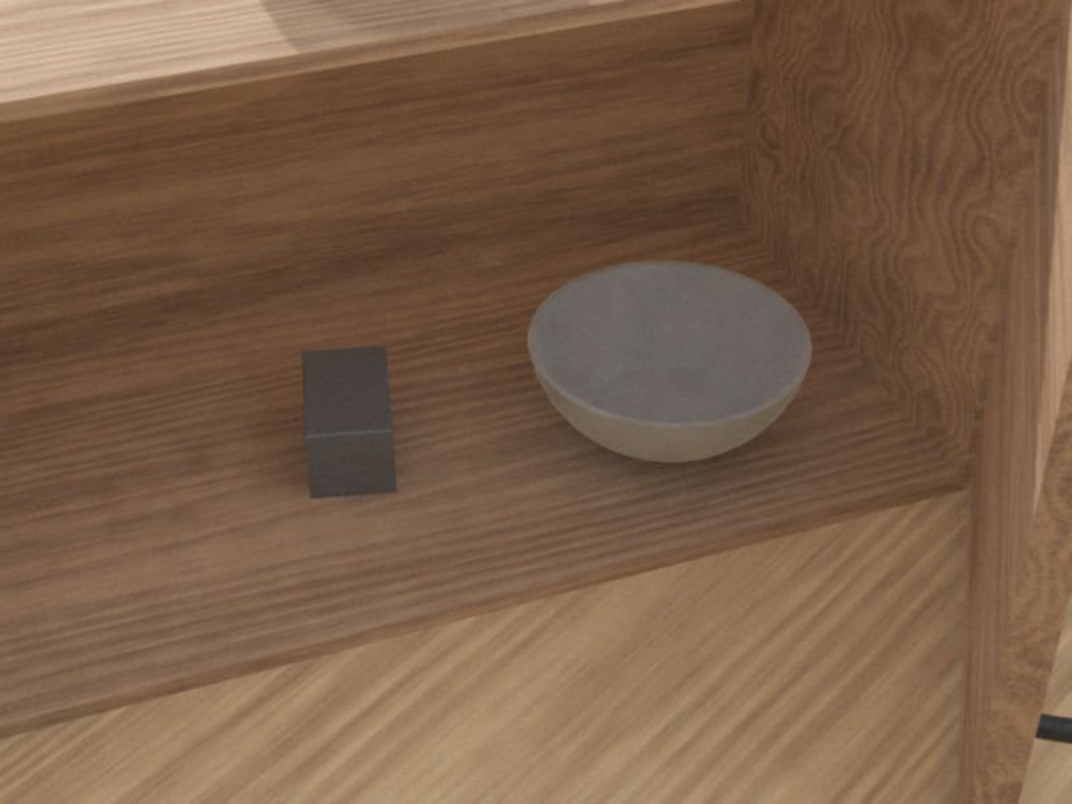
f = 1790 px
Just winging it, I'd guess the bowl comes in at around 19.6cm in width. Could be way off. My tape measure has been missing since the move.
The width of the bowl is 10.8cm.
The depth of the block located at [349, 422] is 68.2cm.
